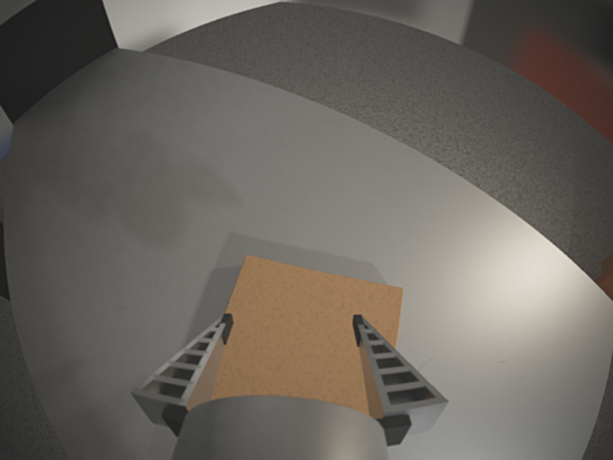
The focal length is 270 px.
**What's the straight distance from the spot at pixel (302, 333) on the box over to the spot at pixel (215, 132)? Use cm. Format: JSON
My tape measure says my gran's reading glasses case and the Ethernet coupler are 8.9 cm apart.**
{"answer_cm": 34.6}

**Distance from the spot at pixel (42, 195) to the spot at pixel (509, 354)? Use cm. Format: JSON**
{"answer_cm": 81}

